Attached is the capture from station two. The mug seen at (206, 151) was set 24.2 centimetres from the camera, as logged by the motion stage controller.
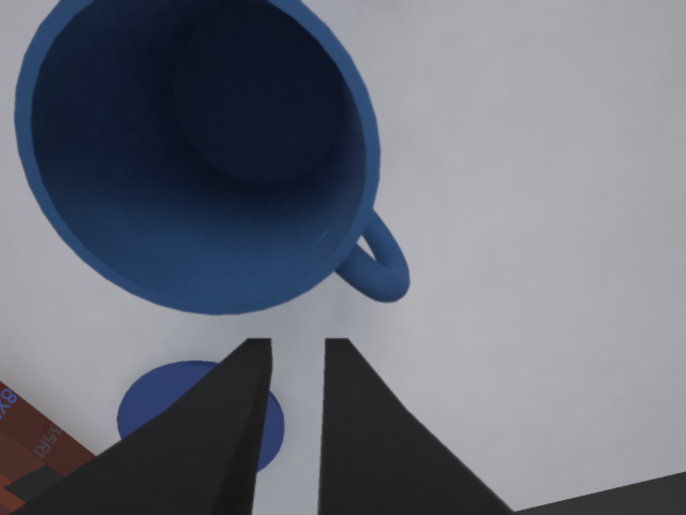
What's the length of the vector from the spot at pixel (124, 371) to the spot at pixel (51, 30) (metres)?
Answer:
~0.257 m.
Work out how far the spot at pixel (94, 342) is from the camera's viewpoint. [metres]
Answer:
~0.299 m.
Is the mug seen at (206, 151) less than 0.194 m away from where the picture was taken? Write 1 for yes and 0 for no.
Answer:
0
